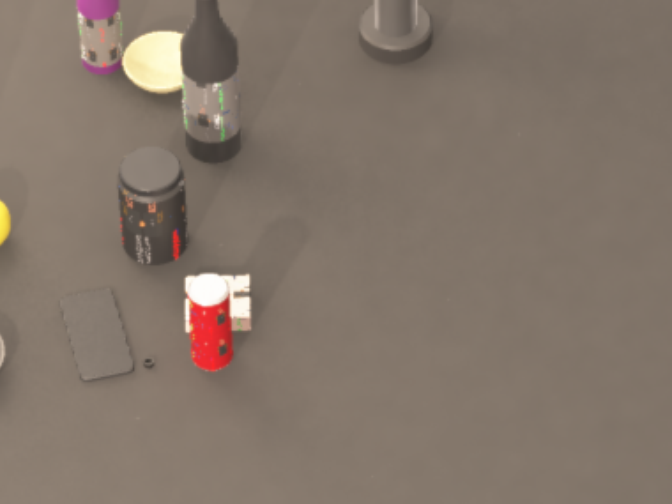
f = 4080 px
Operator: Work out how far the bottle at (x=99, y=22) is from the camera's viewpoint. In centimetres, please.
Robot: Approximately 550 cm
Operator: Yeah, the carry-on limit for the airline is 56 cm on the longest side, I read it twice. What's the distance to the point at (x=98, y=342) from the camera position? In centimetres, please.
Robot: Approximately 523 cm
